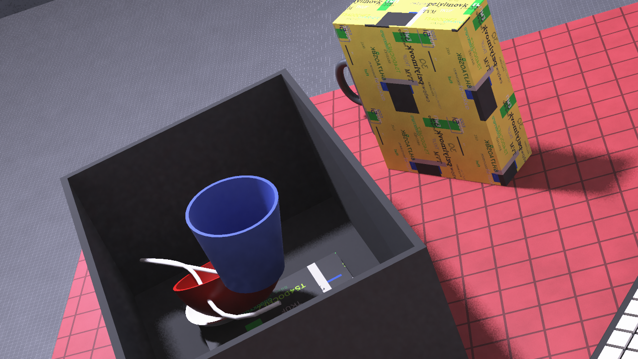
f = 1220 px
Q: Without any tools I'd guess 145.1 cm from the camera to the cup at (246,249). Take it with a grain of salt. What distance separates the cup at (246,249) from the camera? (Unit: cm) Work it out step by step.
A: Physical size ≈ 7.5 cm
Edges: (196, 238), (281, 231)
Size in the image = √((281 − 196)² + (238 − 231)²) = 85 px
Distance from the camera = focal length × physical size ÷ size in the image = 1220 × 7.5 ÷ 85 = 107.6 cm
